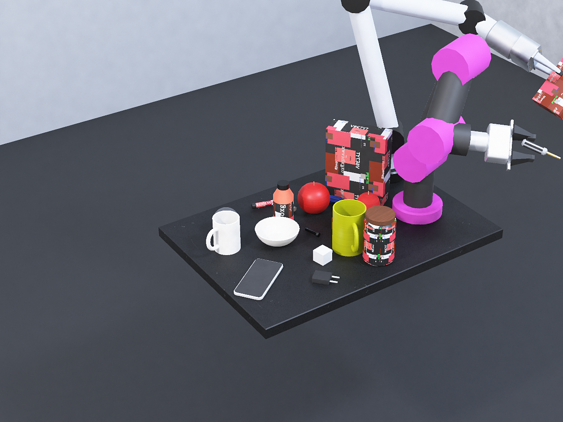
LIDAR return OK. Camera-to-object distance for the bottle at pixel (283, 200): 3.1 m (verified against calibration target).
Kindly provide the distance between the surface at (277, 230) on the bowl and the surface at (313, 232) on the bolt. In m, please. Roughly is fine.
0.1
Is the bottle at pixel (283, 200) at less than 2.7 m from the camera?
no
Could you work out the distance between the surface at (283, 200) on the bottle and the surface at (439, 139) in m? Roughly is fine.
0.5
